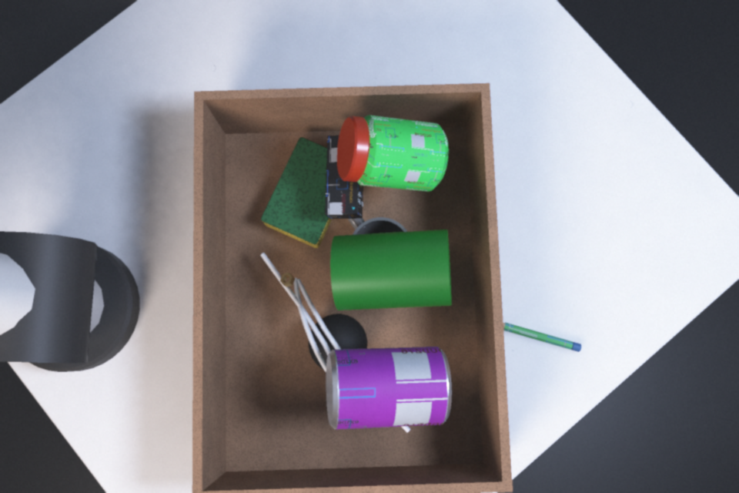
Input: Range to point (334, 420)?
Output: 669 mm
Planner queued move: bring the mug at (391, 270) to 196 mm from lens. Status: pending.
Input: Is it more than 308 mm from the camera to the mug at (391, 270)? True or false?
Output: True
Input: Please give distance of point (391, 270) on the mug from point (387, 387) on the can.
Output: 107 mm
